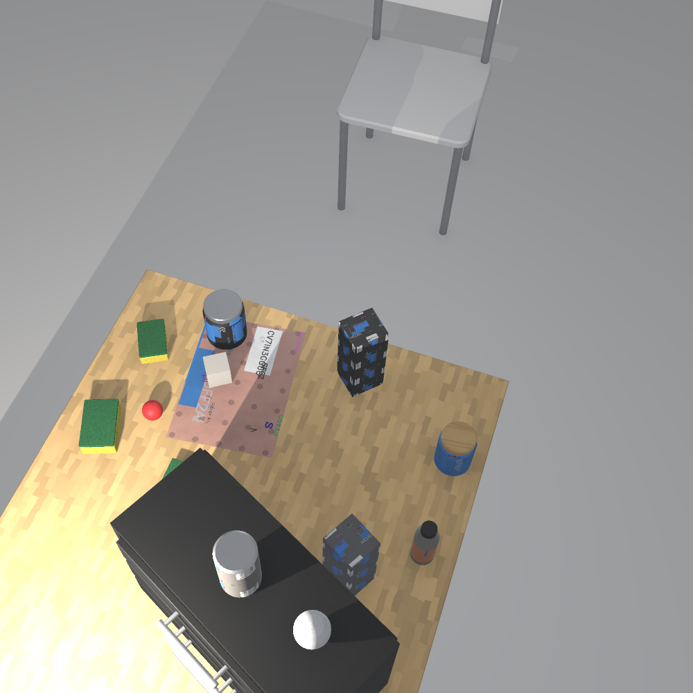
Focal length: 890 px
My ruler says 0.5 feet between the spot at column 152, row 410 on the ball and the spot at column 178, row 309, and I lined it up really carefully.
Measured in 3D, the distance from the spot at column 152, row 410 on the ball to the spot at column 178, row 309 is 0.5 feet.
